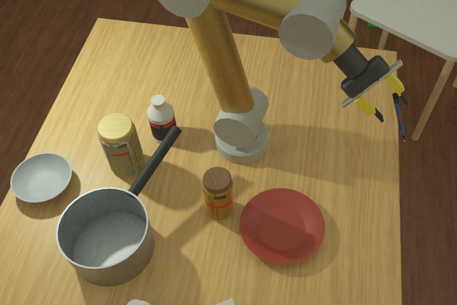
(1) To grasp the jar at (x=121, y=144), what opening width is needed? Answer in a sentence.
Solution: The physical width of the jar at (x=121, y=144) comes out to 73mm.
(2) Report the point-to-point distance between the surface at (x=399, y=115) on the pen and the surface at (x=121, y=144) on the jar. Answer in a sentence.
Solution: Measured point to point, the surface at (x=399, y=115) on the pen and the surface at (x=121, y=144) on the jar are 548mm apart.
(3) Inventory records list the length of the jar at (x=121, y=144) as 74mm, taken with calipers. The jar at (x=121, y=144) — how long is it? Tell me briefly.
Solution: The longest visible dimension of the jar at (x=121, y=144) is 74mm.
